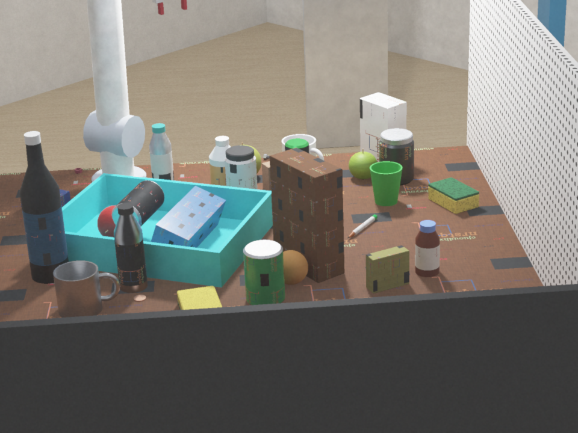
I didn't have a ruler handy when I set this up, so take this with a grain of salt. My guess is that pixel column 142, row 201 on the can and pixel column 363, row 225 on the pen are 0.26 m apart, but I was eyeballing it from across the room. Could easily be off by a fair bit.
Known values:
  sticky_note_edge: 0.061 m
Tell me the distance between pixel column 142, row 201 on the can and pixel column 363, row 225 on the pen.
0.46 m.

